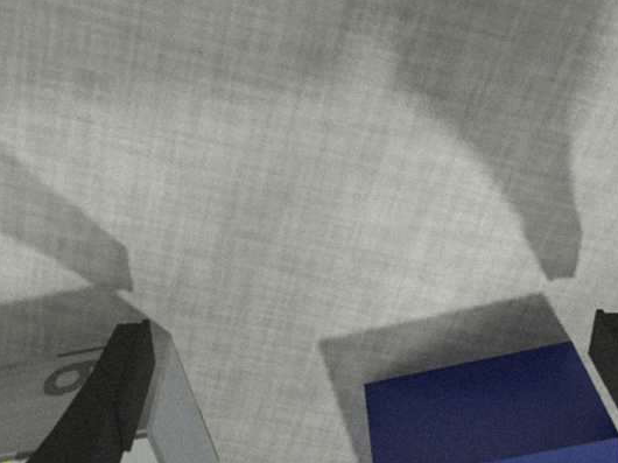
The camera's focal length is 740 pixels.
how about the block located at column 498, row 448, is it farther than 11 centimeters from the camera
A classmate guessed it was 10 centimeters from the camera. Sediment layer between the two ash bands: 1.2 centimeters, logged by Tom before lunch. Yes.
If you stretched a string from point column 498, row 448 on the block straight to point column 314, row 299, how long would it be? 5 centimeters.
